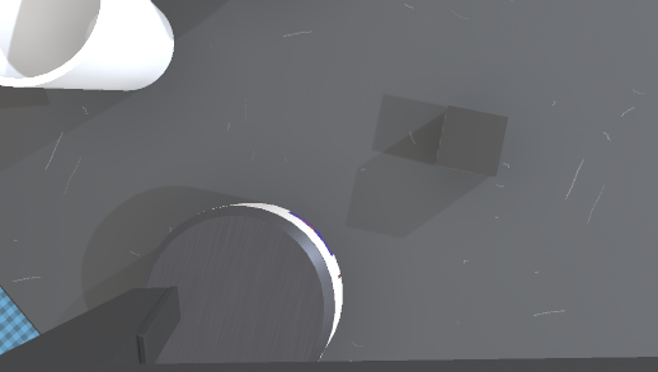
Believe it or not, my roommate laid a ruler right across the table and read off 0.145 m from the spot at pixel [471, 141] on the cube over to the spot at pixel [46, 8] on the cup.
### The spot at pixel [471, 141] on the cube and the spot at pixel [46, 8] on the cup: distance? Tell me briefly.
I get 0.145 m.

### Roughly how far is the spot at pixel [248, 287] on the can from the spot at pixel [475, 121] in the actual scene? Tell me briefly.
It comes to 0.089 m.

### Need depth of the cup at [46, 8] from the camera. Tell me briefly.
The depth is 0.217 m.

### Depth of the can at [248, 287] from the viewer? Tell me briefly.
0.208 m from the camera.

